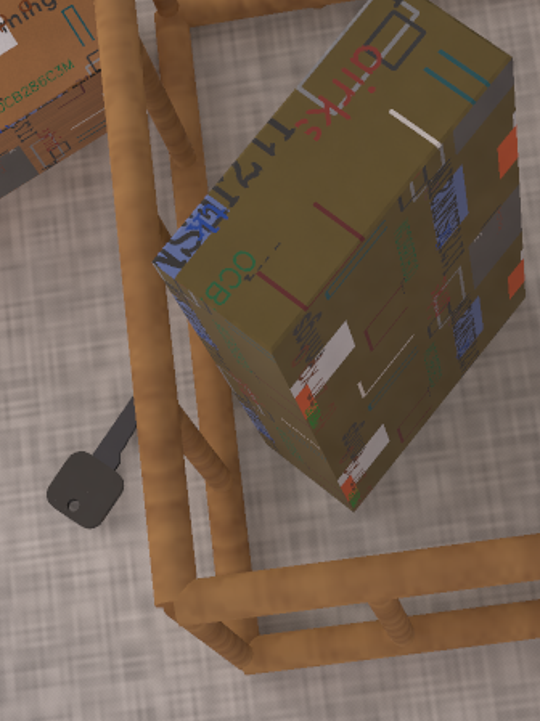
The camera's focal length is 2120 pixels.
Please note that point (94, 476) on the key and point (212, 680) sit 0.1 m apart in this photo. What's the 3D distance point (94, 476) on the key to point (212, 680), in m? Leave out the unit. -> 0.1
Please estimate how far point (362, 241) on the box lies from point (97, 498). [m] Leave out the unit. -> 0.301
